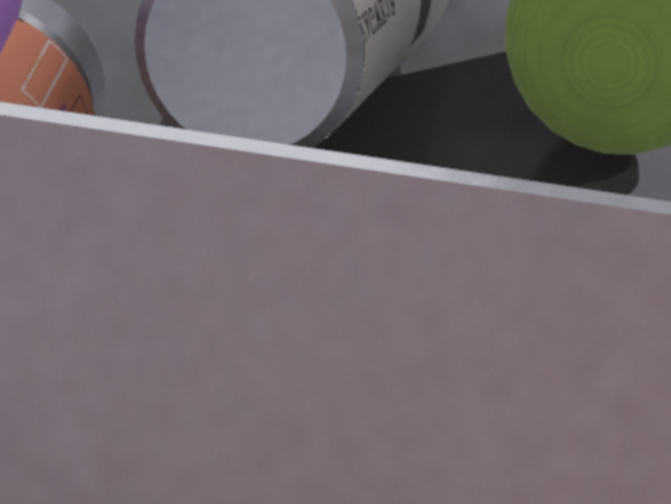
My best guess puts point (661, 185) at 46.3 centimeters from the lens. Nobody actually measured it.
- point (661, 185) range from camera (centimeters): 143.7
